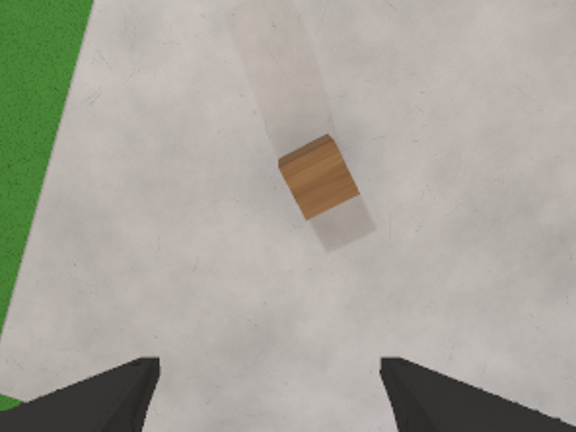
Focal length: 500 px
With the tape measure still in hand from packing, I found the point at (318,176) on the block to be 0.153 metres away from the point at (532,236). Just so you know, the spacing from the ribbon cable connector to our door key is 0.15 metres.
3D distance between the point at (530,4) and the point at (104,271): 0.302 metres
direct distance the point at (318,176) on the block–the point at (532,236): 0.153 metres
